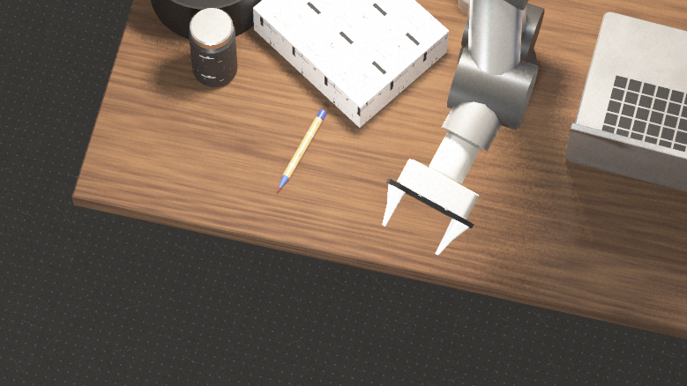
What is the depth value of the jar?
approx. 285 centimeters

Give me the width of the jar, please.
approx. 6 centimeters

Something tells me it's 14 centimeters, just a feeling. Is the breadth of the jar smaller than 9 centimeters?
yes

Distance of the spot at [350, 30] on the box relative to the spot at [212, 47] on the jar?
approx. 19 centimeters

